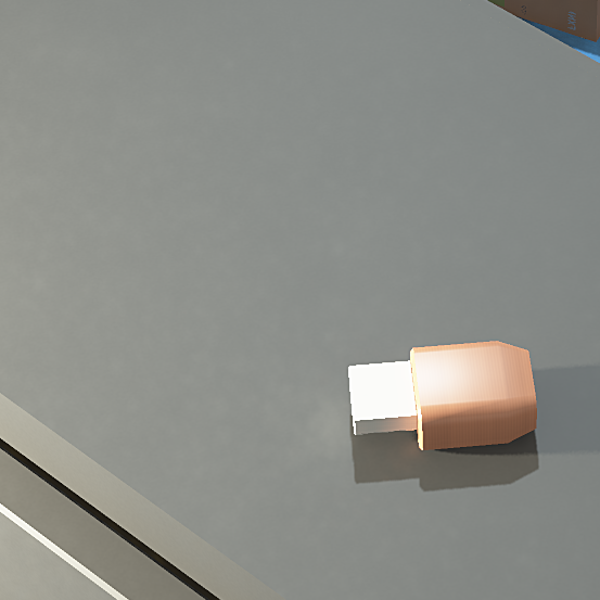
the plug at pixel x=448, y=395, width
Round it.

2 centimetres

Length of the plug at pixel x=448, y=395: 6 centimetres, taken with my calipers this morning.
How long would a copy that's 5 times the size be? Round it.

30 centimetres

